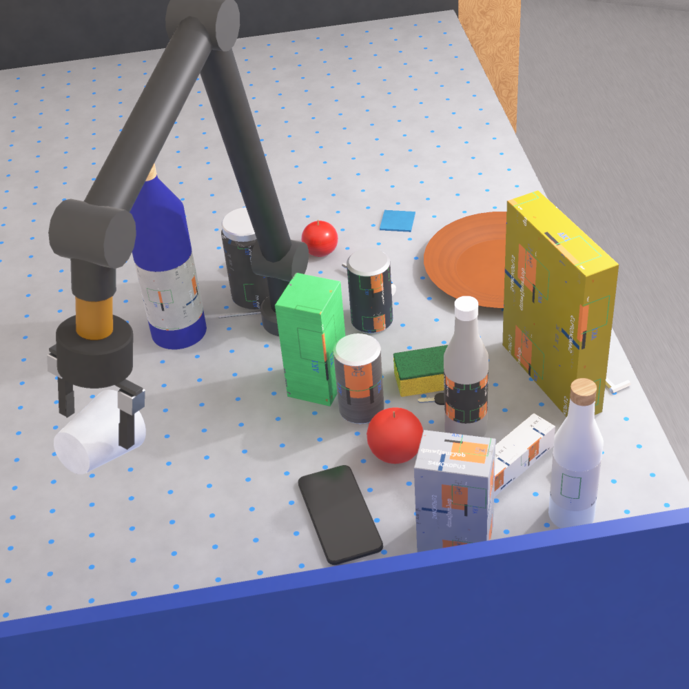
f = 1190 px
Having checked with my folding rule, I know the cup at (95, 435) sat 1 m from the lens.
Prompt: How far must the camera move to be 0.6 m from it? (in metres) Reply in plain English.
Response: It works out to 0.4 m.

